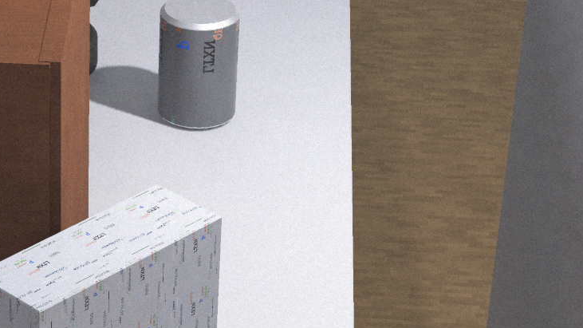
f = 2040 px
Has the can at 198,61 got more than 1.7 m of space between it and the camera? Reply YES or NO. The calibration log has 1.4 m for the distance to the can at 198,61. NO.
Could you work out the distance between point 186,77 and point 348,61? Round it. 0.2 m.
